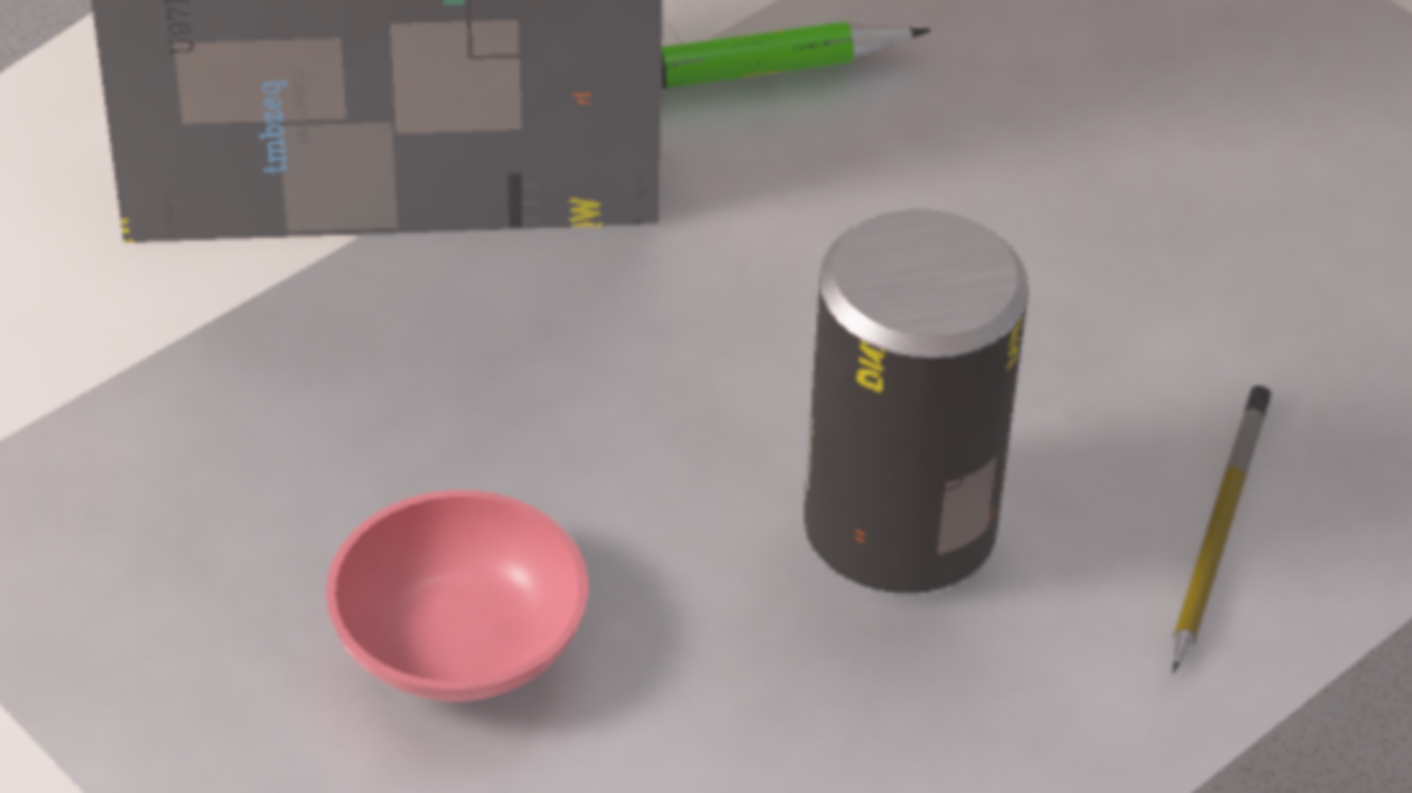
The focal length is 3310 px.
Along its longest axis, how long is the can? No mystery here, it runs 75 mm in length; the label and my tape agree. 75 mm
